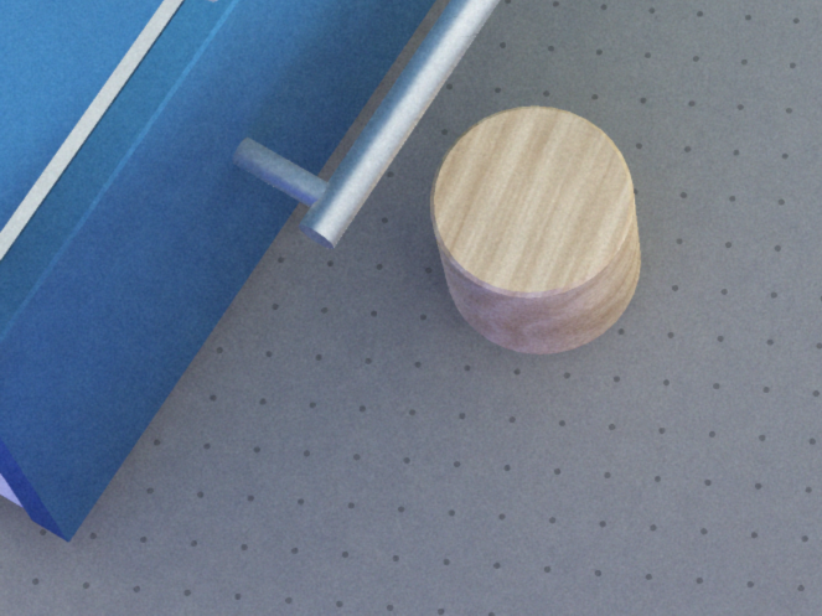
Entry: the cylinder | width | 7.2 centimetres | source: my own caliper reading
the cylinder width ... 7.2 centimetres
